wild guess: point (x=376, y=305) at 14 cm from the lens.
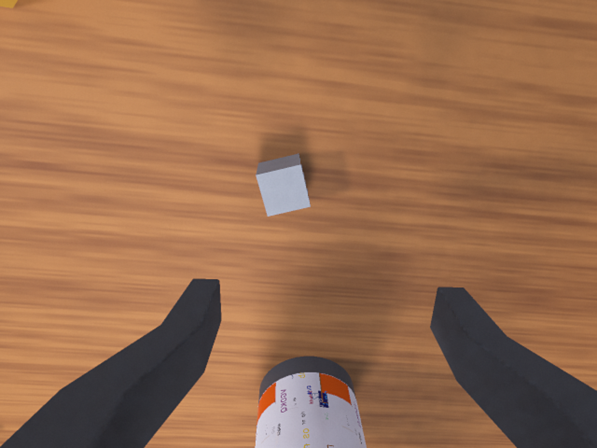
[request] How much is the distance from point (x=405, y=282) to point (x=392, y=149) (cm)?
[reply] 8.7 cm
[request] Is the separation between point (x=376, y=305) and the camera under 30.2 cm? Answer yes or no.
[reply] yes
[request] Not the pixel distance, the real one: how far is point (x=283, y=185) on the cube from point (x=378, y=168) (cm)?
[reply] 5.8 cm
